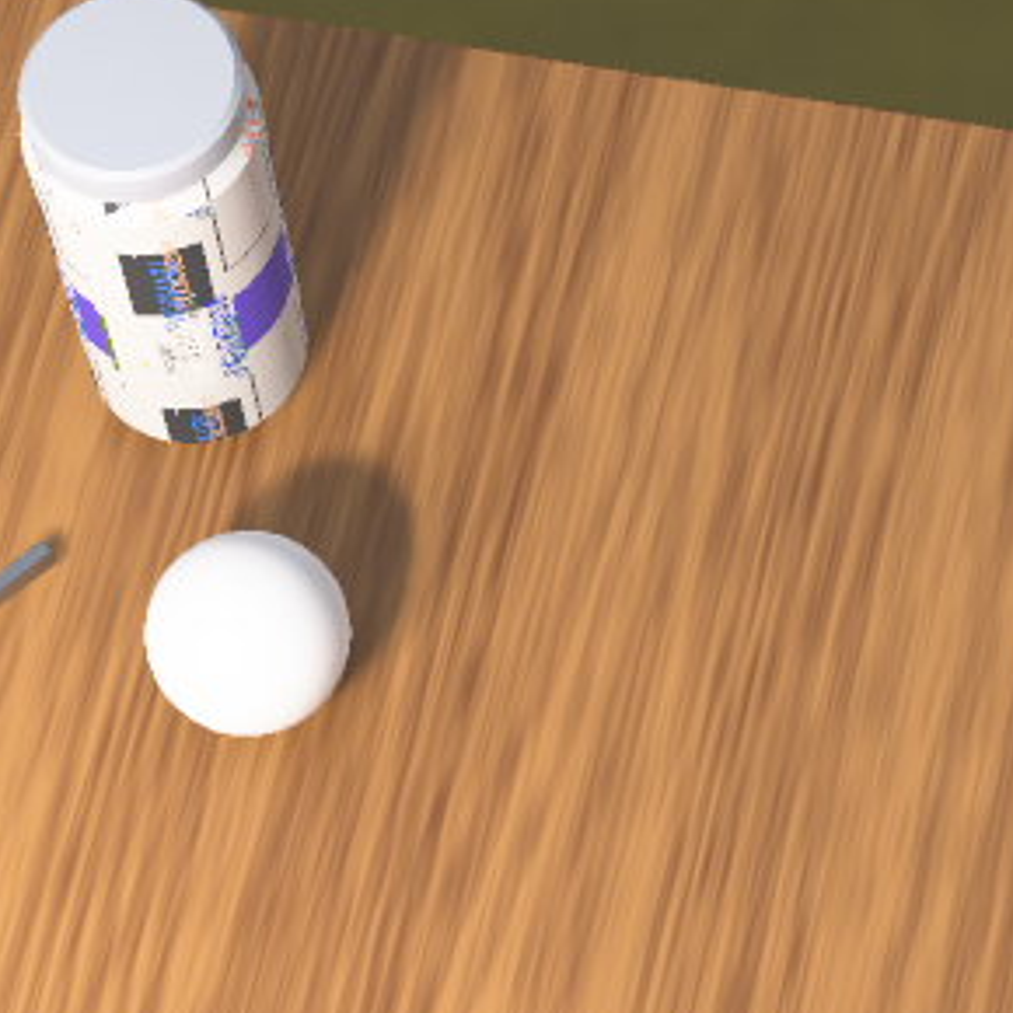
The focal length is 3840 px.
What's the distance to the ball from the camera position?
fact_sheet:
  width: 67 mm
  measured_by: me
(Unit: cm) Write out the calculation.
Physical size ≈ 6.7 cm (from the question)
Endpoints: (176, 703), (319, 560)
Apparent size = √((319 − 176)² + (703 − 560)²) = 202 px
Depth = focal length × physical size / apparent size = 3840 × 6.7 / 202 = 127.4 cm
